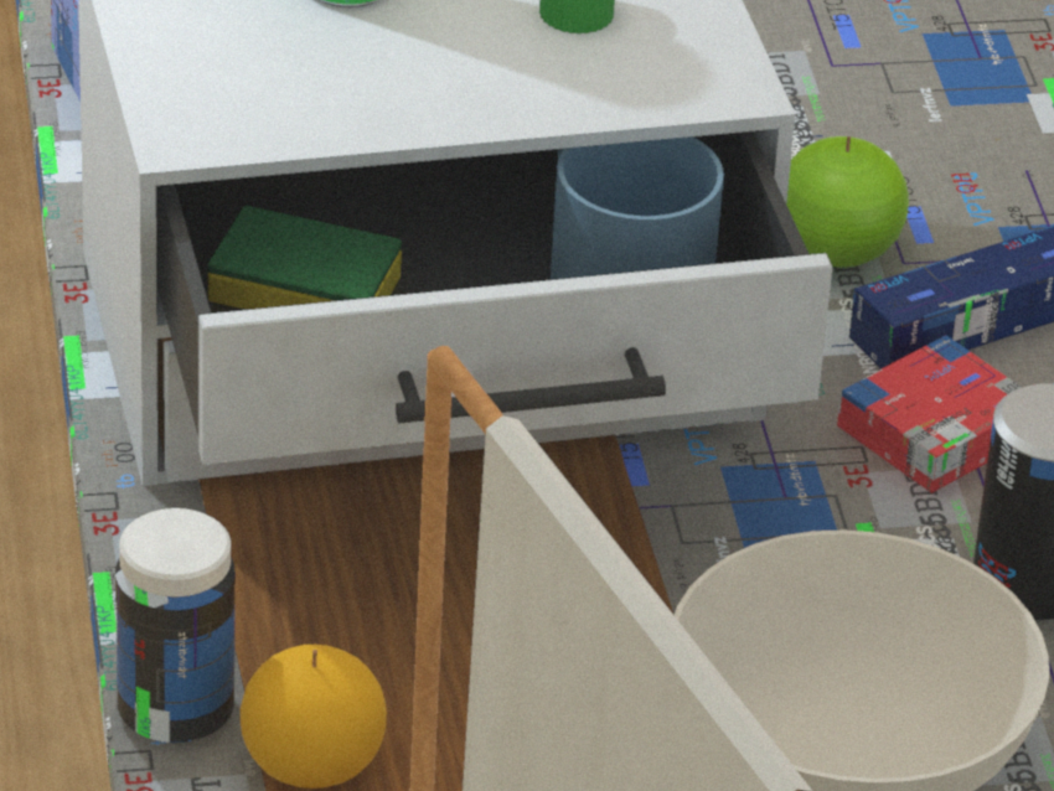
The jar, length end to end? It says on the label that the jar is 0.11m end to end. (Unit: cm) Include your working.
True span = 11.0 cm, as given
There's nothing to calculate: the length is 11.0 cm.
